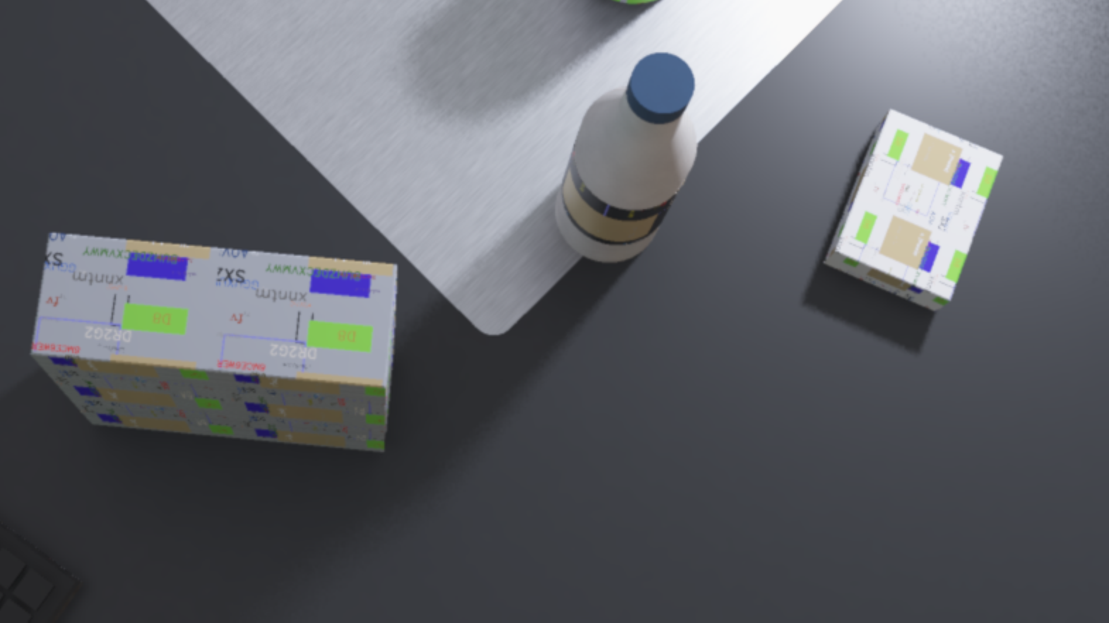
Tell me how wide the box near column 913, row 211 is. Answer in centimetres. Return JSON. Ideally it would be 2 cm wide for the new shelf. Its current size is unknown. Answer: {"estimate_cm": 7}
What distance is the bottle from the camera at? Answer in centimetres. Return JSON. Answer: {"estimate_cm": 96}
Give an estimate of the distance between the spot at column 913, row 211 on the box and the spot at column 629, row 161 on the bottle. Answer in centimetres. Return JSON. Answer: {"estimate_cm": 22}
